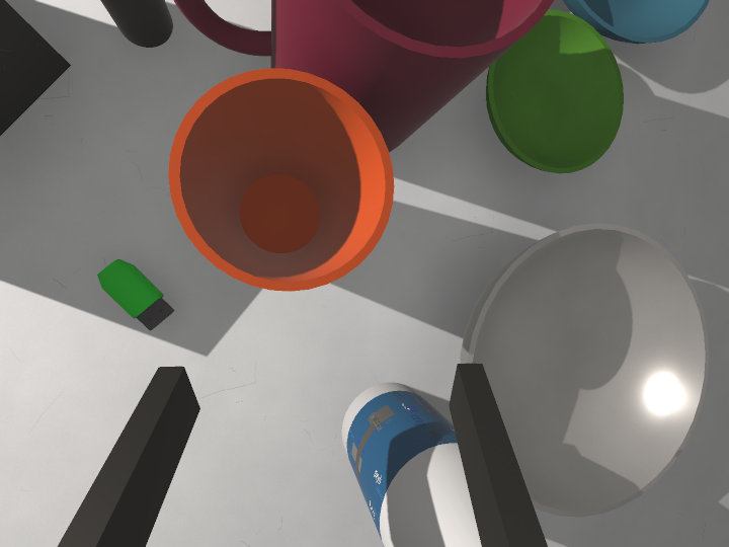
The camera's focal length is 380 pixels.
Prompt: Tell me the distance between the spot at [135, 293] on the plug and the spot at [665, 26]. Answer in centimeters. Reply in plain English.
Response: Straight-line distance, the spot at [135, 293] on the plug to the spot at [665, 26]: 34.4 cm.

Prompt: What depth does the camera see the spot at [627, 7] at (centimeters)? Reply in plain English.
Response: The scene depth at the spot at [627, 7] is 24.9 cm.

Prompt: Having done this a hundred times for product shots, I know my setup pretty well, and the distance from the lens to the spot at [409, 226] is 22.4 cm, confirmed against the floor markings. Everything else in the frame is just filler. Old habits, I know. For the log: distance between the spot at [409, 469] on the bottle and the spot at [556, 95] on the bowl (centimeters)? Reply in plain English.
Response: The spot at [409, 469] on the bottle and the spot at [556, 95] on the bowl are 23.5 cm apart.

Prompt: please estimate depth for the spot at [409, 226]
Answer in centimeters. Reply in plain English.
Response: The distance between the lens and the spot at [409, 226] is 22.4 cm.

